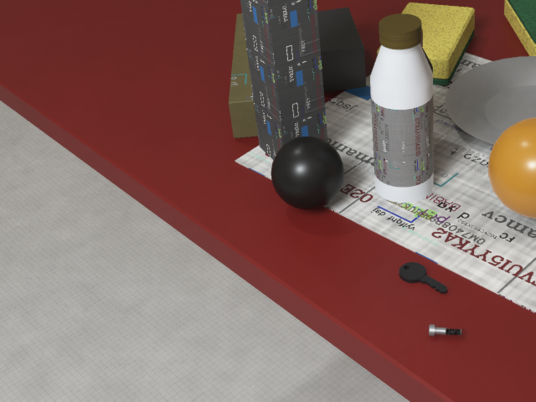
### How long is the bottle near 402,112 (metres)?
approximately 0.147 m

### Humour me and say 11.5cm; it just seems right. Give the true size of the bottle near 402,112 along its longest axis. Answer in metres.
approximately 0.147 m

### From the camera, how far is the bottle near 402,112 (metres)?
approximately 0.701 m

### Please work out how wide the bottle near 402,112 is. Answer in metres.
approximately 0.045 m

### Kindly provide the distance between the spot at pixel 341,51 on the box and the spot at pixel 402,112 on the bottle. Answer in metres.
approximately 0.187 m

